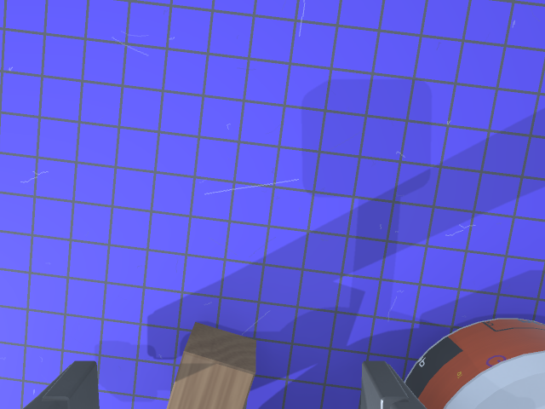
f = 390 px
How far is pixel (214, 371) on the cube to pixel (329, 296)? Approximately 54 millimeters
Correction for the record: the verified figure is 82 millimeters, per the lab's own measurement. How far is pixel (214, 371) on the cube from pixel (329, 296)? 82 millimeters
